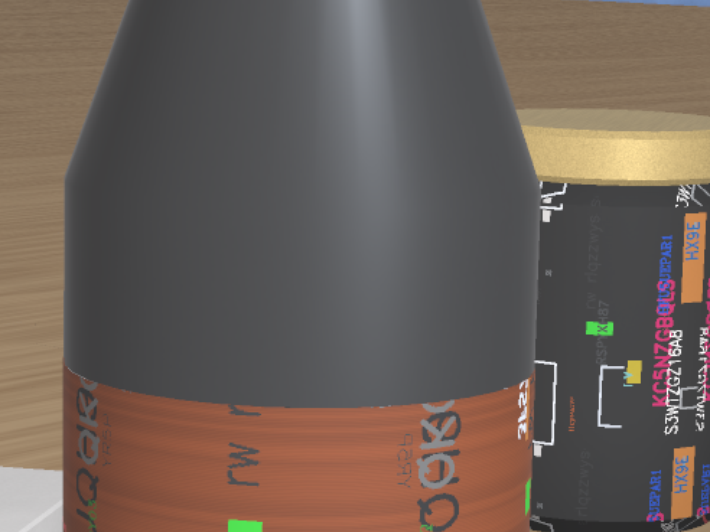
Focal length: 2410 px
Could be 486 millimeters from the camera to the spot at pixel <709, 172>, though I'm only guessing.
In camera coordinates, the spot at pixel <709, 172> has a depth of 663 millimeters.
